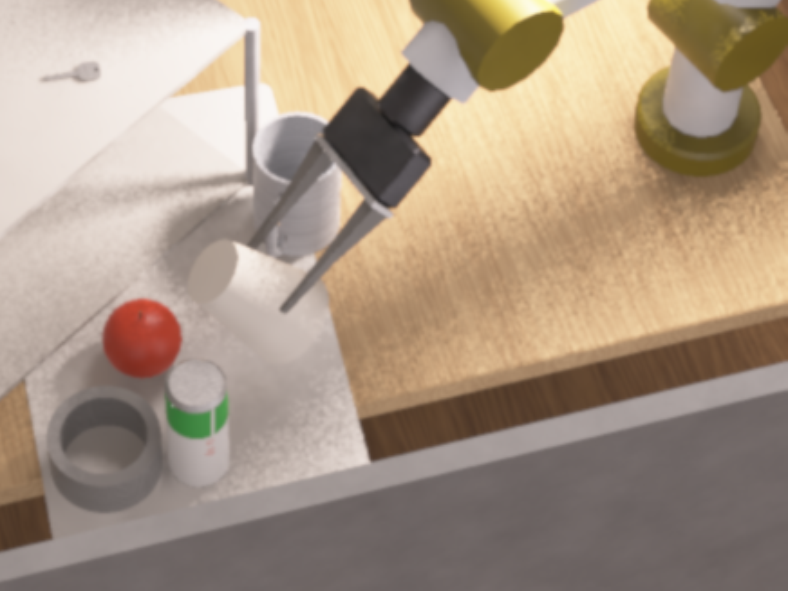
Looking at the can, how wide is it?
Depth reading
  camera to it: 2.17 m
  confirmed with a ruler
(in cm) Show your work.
Depth ~ 217.0 cm, as given
Edge pixels: (167, 424), (229, 421)
Size in pixels = sqrt((229 - 167)**2 + (424 - 421)**2) = 62 px
Focal length ~ 2590 px
True size = depth * size in pixels / focal length = 217.0 * 62 / 2590 = 5.2 cm
